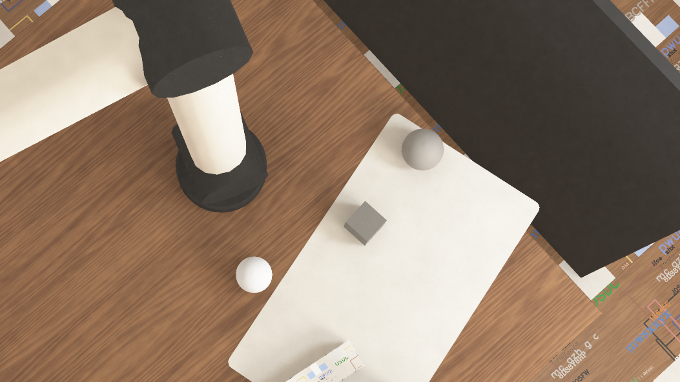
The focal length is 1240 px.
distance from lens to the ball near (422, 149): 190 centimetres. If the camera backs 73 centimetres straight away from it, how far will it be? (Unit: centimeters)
263

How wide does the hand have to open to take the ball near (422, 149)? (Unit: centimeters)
6

